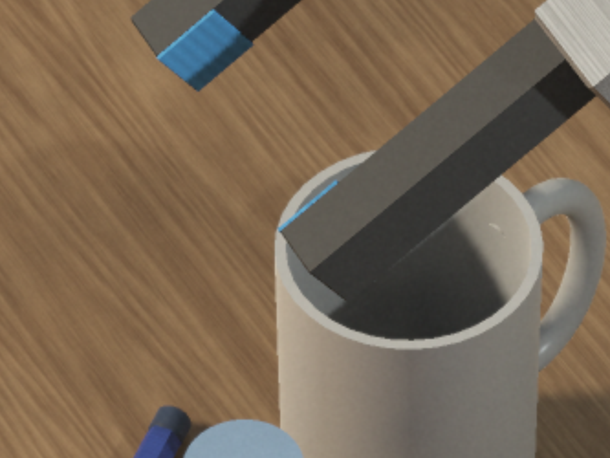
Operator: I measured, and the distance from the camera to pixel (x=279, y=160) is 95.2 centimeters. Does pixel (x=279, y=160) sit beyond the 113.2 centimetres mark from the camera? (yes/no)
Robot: no
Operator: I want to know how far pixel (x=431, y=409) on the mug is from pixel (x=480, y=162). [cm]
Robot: 21.7 centimetres
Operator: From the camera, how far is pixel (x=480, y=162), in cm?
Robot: 61.6 centimetres
